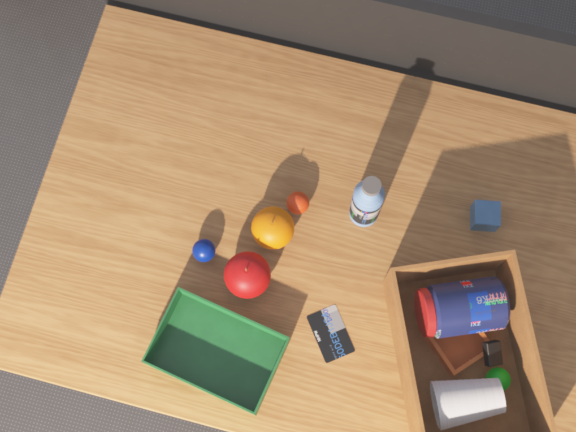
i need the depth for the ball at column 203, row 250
approx. 1.37 m
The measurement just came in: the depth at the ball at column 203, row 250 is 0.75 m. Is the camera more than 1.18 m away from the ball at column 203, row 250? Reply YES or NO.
NO
